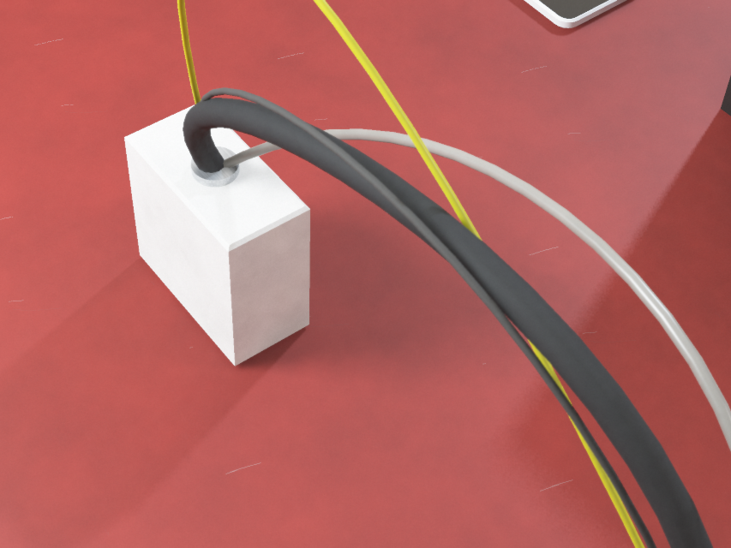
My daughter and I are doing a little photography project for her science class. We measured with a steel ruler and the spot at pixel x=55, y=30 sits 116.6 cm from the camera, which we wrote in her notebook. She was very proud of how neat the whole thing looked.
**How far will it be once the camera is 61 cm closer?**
That would be 55.6 cm.

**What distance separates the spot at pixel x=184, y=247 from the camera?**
Depth: 91.8 cm.

